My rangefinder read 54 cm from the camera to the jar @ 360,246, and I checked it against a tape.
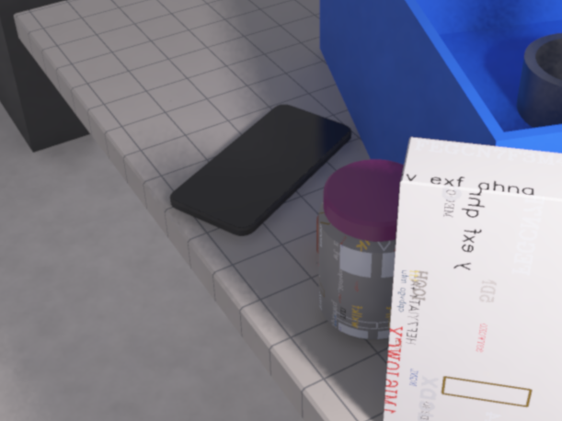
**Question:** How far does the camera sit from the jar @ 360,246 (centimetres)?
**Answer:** 54 cm.

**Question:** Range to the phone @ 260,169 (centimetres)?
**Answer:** 71.9 cm.

